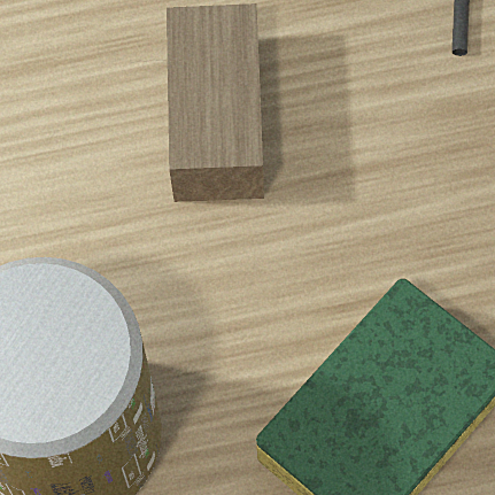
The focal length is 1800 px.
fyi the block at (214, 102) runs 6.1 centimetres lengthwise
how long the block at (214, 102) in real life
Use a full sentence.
Along its longest axis, the block at (214, 102) measures 6.1 centimetres.
